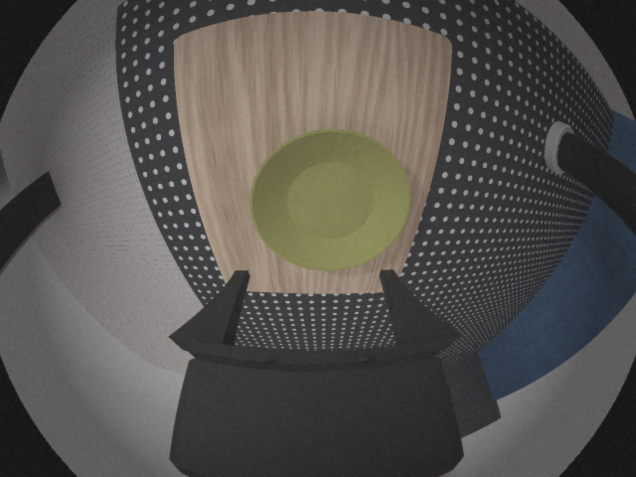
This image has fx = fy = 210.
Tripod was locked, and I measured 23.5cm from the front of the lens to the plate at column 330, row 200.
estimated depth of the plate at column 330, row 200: 23.5cm
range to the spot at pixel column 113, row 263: 120.1cm
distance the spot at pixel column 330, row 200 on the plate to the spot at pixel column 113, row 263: 204.1cm
